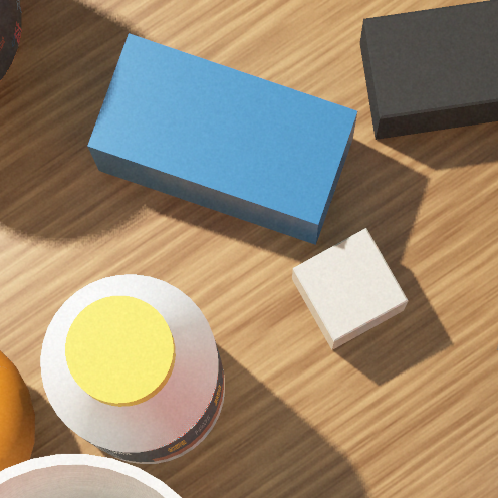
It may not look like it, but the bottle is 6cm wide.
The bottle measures 6cm across.
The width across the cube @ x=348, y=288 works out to 3.4cm.
